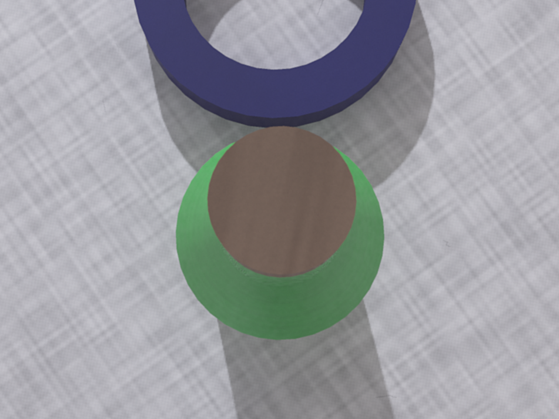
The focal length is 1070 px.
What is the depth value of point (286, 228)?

21.5 cm

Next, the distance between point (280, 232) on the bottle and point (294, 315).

7.6 cm

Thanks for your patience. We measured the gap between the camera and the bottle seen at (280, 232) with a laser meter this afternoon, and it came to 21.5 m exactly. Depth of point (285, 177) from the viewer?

21.6 cm

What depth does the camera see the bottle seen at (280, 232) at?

That 21.5 m doesn't fit this picture. I'd estimate 21.5 cm.

